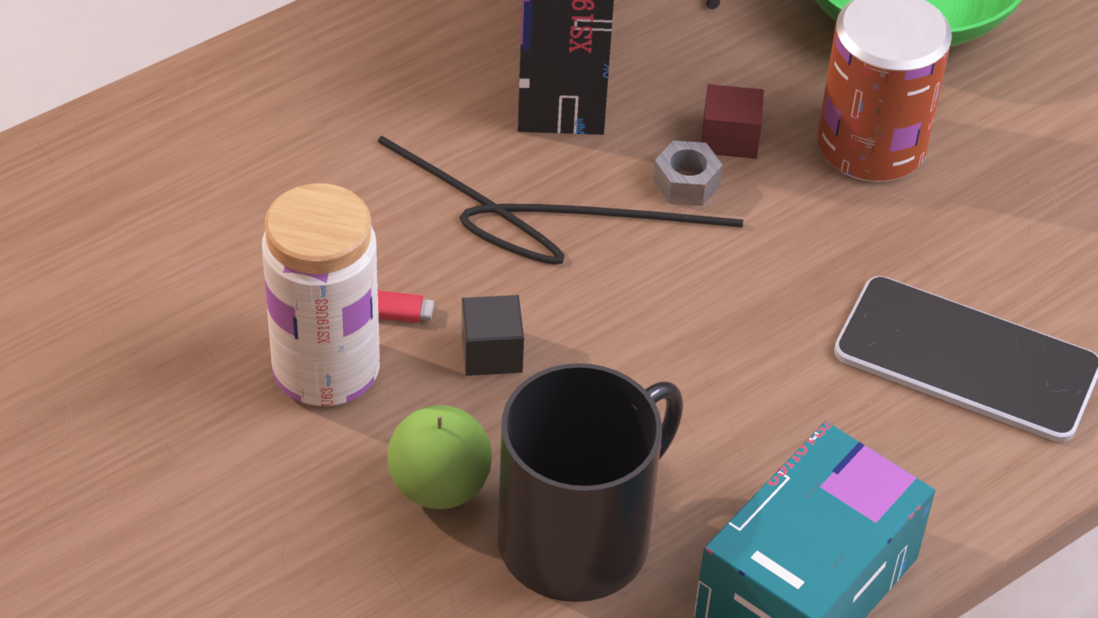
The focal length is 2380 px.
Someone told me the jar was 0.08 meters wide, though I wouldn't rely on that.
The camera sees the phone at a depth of 1.48 meters.
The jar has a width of 0.06 meters.
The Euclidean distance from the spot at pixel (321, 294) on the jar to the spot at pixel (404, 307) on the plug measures 0.13 meters.
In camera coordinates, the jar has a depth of 1.36 meters.
